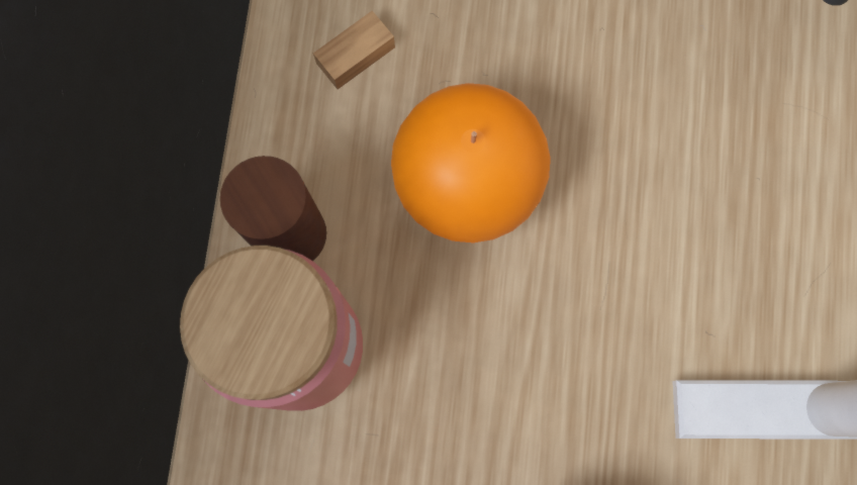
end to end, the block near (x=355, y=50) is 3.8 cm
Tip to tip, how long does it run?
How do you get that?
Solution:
Actual size = 3.8 cm (from the question)
There's nothing to calculate: the length is 3.8 cm.
